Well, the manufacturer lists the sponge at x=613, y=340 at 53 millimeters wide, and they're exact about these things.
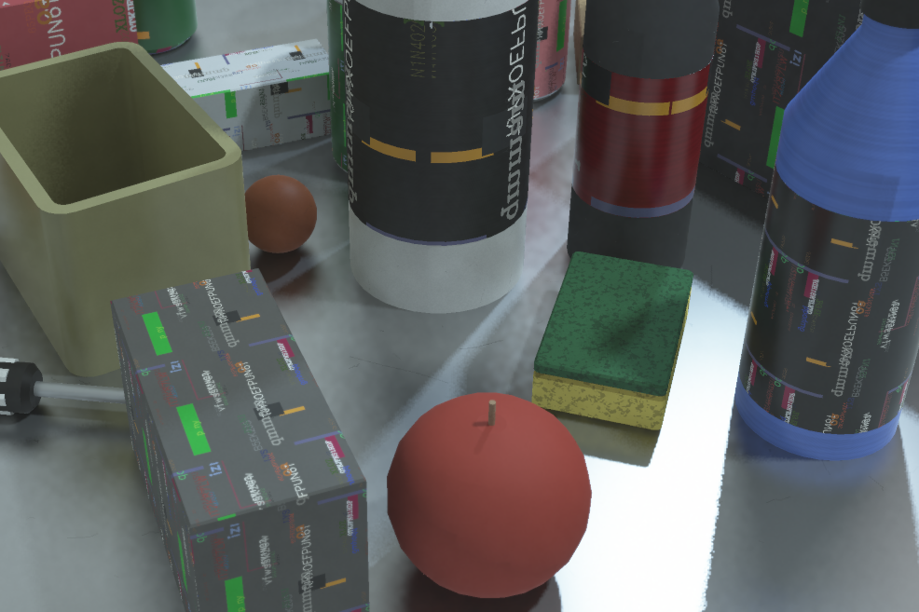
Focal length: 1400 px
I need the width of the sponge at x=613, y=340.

53 millimeters.

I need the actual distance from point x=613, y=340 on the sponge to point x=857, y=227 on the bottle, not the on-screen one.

117 millimeters.

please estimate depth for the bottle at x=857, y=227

476 millimeters.

